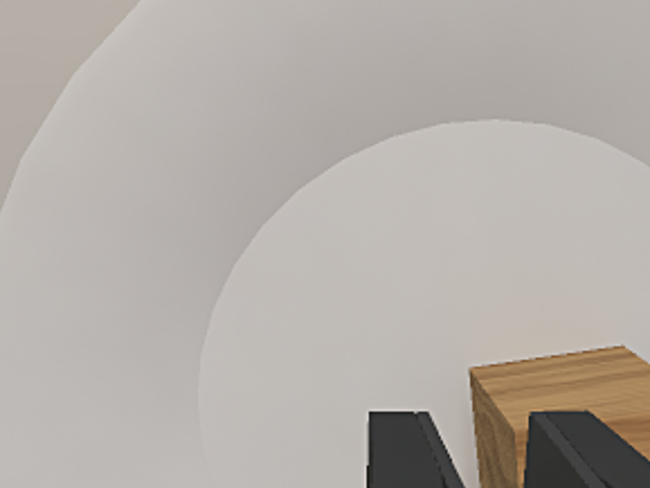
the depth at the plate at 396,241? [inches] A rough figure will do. about 6in
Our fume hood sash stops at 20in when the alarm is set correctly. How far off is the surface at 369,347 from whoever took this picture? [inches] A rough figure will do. about 7in
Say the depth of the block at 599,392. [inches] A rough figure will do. about 6in
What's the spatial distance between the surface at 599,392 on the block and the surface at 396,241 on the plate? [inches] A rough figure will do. about 2in
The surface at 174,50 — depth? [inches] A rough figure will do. about 6in
